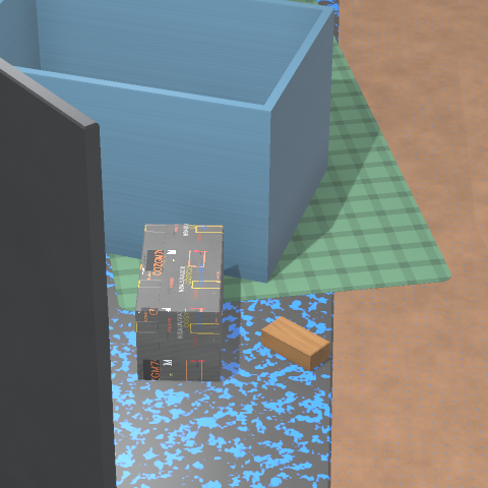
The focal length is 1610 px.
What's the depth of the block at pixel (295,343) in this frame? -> Roughly 1.3m from the viewpoint.
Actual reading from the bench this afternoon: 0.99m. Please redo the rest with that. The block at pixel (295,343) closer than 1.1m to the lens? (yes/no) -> yes
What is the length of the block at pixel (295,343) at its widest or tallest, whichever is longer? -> 0.04m end to end.
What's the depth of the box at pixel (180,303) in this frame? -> 0.96m.
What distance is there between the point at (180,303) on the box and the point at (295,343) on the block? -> I get 0.08m.
